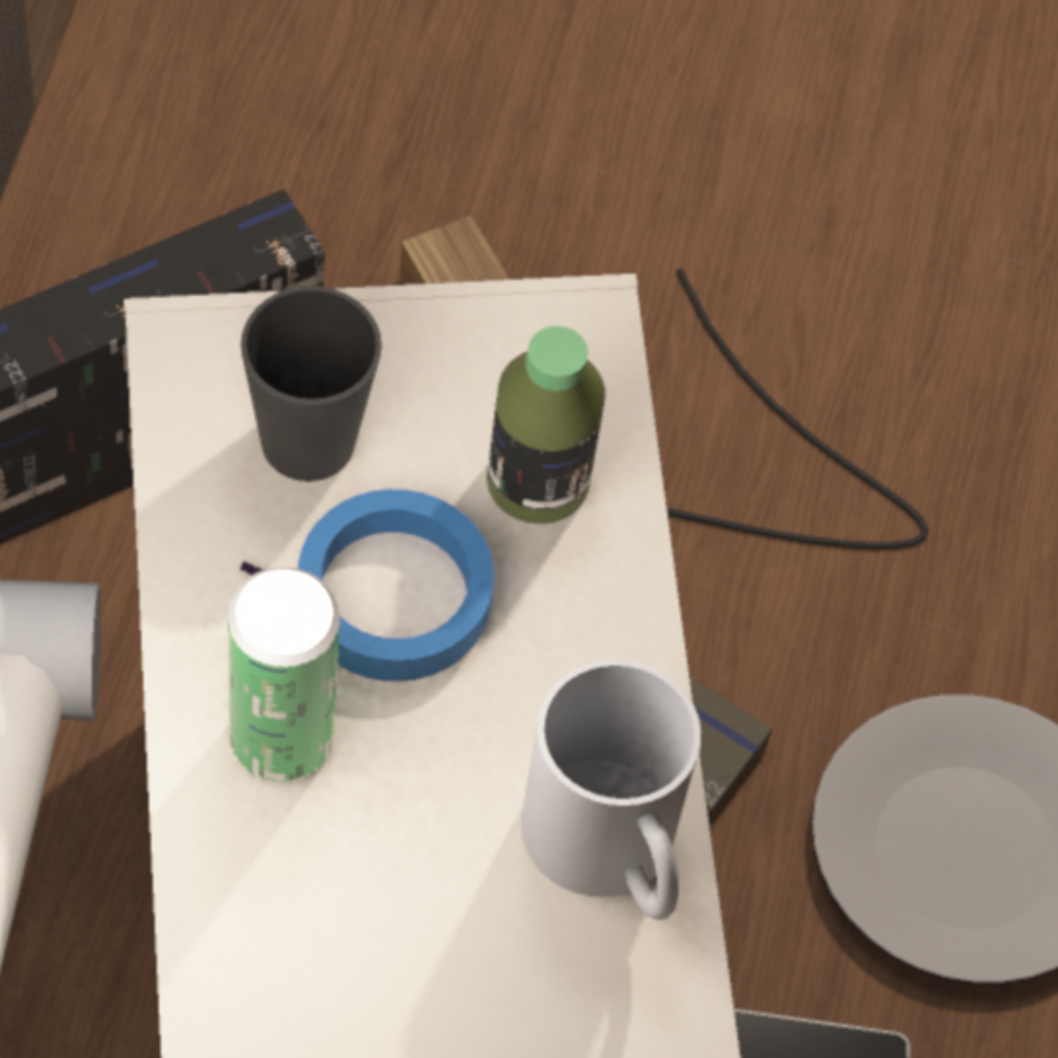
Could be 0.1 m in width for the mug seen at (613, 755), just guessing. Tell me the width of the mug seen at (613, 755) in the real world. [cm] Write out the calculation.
Distance ~ 154.5 cm
Endpoints: (529, 774), (685, 796)
Apparent span = sqrt((685 - 529)**2 + (796 - 774)**2) = 158 px
Focal length ~ 3270 px
Physical span = distance * apparent span / focal length = 154.5 * 158 / 3270 = 7.5 cm
